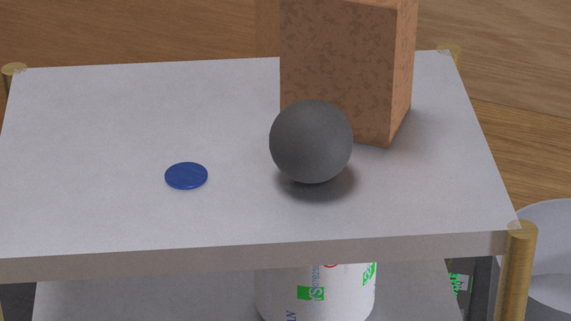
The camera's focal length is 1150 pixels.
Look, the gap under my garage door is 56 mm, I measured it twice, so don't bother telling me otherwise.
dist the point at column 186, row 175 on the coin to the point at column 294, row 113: 67 mm
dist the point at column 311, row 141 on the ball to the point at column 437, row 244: 79 mm
